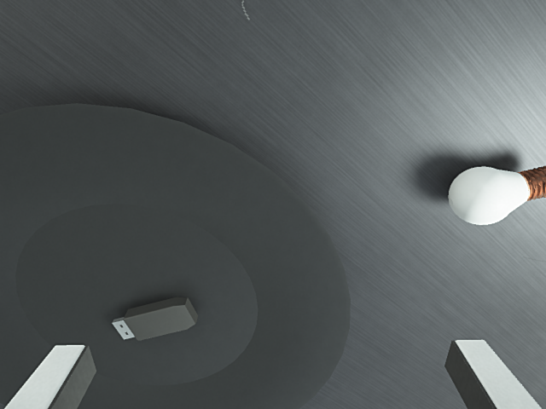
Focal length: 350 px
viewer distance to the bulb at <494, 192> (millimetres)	146
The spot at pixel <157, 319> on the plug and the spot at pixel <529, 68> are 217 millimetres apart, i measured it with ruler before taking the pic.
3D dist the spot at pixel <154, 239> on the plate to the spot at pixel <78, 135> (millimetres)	62
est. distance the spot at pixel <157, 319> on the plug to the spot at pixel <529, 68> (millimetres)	217
